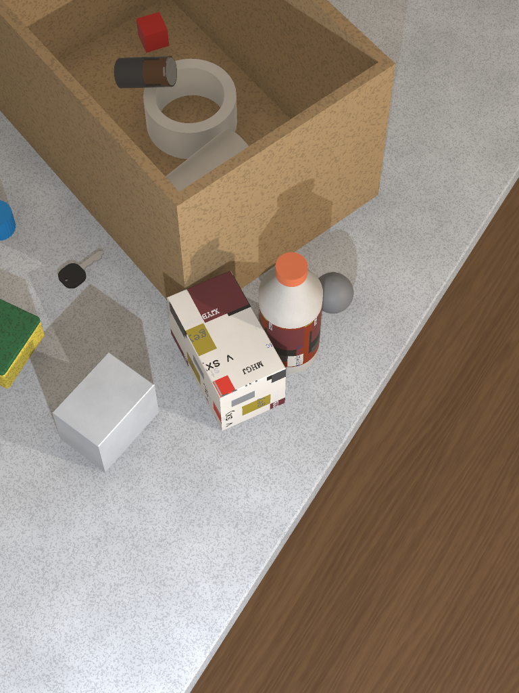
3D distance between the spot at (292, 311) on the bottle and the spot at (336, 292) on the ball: 0.11m
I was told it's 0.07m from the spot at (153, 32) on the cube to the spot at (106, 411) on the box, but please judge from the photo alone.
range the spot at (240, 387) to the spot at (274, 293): 0.1m
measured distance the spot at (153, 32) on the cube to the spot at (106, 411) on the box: 0.5m
